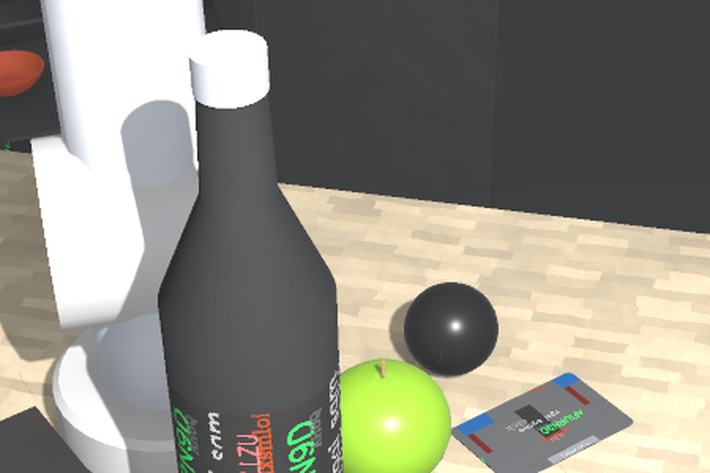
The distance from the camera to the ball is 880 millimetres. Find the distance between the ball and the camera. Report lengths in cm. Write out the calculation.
Depth ≈ 88.0 cm, as given
There's nothing to calculate: the depth is 88.0 cm.
